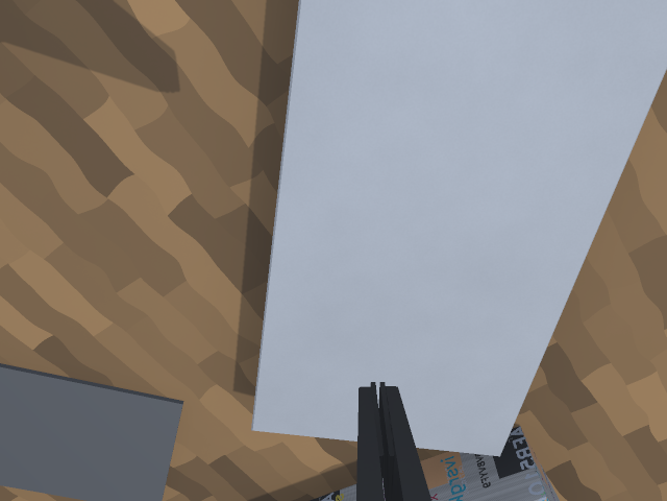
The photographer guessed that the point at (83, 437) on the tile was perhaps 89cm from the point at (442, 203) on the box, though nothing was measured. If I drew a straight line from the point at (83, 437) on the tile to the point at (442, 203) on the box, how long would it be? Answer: 23.6cm
